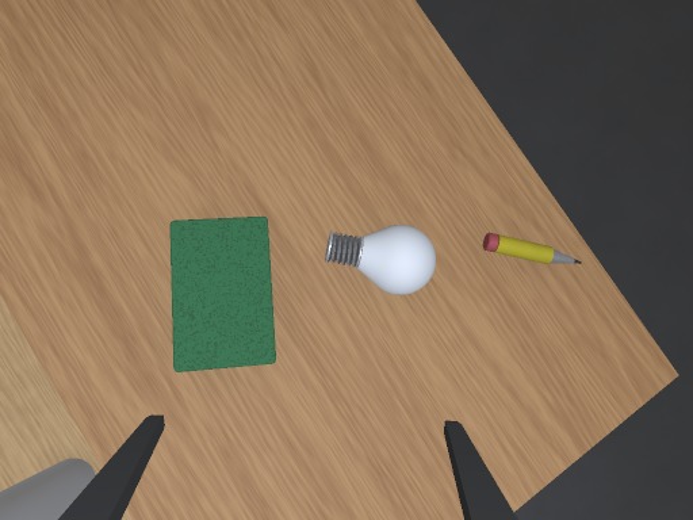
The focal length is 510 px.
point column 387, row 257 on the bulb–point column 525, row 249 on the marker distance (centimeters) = 13.5
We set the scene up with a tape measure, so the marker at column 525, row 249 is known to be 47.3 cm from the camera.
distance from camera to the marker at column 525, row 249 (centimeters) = 47.3
